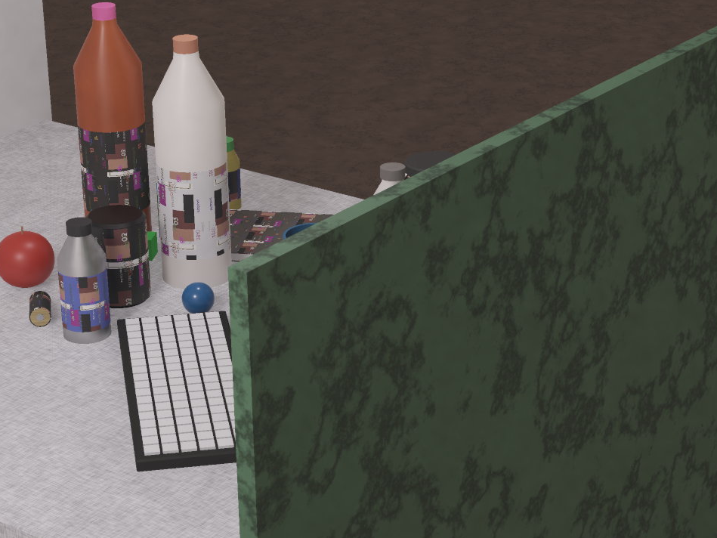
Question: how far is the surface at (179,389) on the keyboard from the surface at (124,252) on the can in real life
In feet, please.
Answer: 0.9

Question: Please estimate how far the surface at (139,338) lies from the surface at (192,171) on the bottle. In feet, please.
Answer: 0.8

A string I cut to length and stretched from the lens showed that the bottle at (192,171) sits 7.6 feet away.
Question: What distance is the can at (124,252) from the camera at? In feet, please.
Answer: 7.5

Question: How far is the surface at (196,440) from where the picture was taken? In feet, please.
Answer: 6.5

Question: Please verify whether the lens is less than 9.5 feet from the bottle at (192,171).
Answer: Yes

